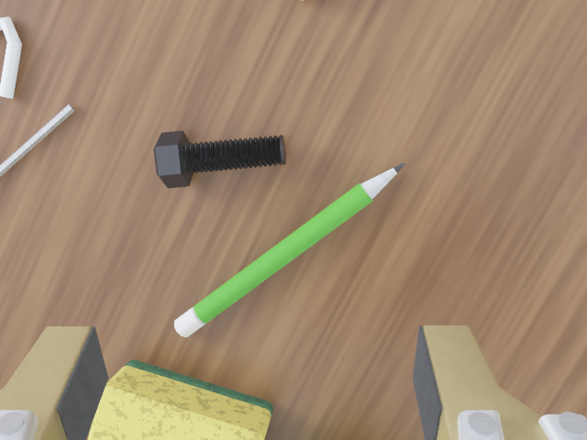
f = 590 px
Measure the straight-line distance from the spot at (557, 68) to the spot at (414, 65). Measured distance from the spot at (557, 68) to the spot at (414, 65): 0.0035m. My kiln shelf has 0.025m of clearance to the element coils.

That 0.0035m doesn't fit this picture. I'd estimate 0.053m.

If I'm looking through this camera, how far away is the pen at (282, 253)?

Looks like 0.231m.

